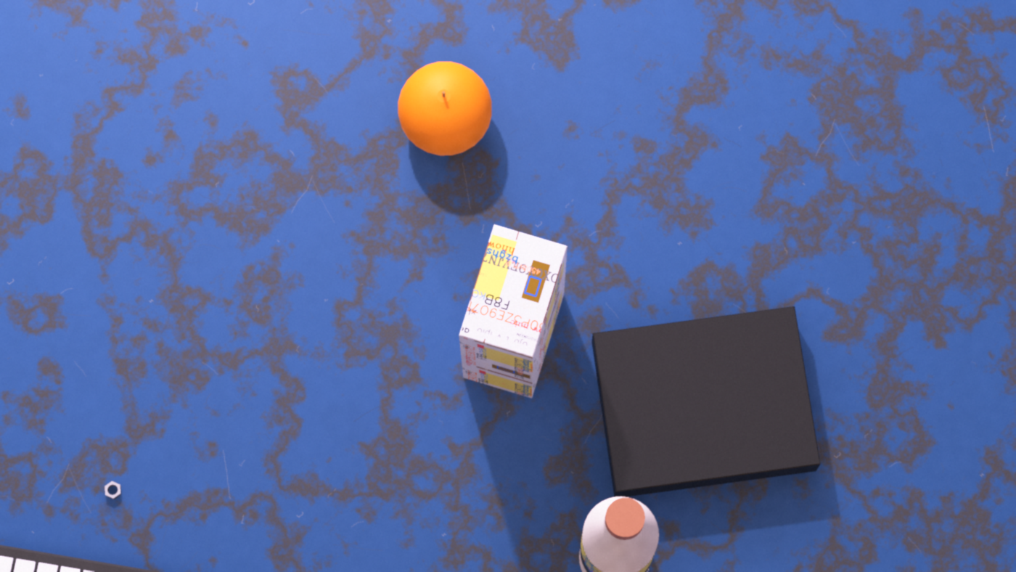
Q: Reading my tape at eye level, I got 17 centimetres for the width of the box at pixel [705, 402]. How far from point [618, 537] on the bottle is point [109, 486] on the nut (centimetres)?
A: 47 centimetres
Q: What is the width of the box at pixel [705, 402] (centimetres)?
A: 17 centimetres
